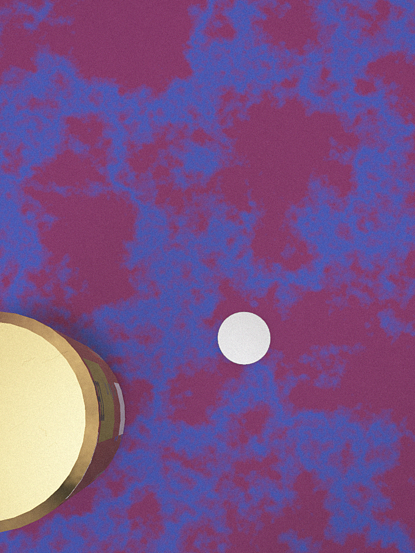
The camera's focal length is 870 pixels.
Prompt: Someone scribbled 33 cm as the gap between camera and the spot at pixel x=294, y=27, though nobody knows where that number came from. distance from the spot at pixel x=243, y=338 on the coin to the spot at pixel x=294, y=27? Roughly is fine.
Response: 15 cm

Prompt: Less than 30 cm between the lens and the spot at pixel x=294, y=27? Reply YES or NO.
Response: NO

